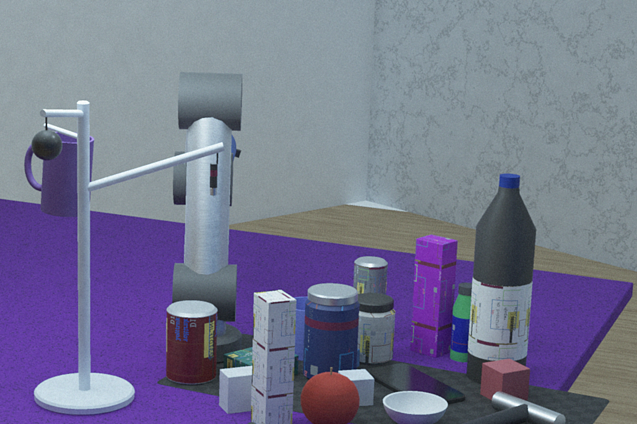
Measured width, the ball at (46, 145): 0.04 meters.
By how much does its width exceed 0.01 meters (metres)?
That comes to 0.03 meters.
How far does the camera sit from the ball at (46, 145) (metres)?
It's 1.89 meters away.
